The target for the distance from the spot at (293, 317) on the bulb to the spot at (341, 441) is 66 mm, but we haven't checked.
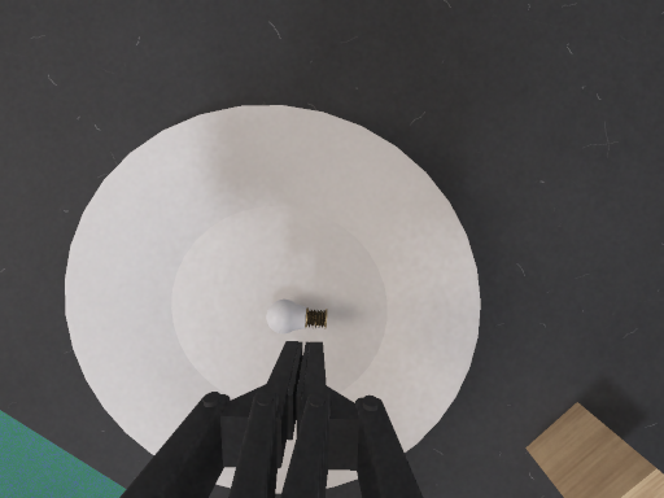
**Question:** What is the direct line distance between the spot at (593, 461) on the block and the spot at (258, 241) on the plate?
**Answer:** 234 mm

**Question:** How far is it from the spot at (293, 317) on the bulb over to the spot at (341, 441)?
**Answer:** 82 mm

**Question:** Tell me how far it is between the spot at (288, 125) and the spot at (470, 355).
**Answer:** 160 mm

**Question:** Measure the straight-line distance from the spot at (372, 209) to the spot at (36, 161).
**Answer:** 188 mm

